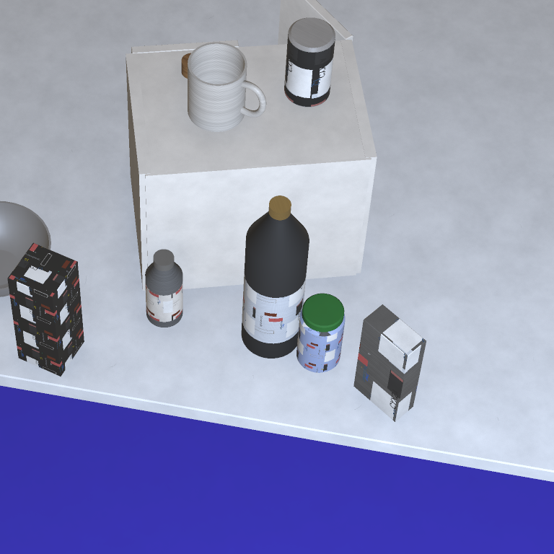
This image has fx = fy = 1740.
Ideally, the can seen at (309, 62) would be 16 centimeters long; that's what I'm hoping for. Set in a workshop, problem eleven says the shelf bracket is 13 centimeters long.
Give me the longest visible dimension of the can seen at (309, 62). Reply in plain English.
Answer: Looks like 13 centimeters.
